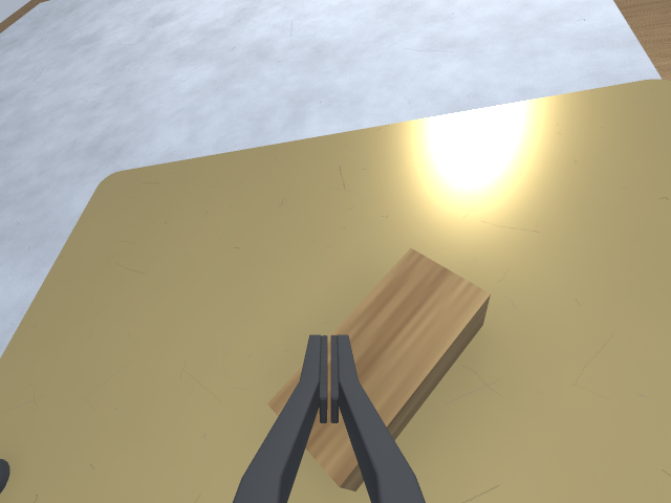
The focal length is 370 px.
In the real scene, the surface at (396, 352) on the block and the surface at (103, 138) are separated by 0.34m, point to point.
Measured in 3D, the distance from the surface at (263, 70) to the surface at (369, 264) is 0.25m.
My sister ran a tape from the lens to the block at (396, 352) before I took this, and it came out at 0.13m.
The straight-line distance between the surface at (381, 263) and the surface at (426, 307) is 0.05m.
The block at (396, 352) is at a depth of 0.13m.
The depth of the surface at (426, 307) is 0.14m.
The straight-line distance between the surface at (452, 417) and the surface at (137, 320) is 0.17m.
